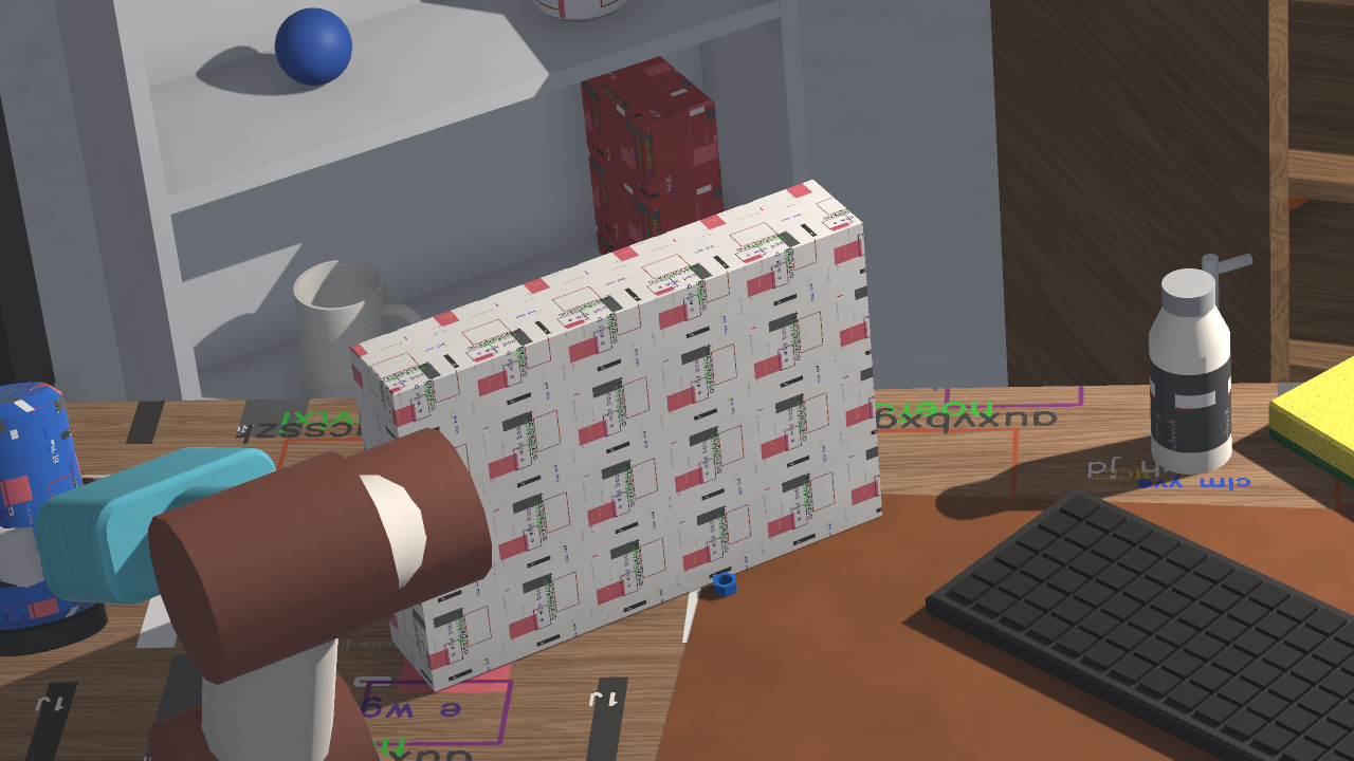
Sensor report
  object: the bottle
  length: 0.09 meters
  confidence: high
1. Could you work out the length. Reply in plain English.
It's 0.09 meters long.
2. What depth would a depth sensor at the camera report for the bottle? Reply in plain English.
The camera is 1.87 meters from the bottle.
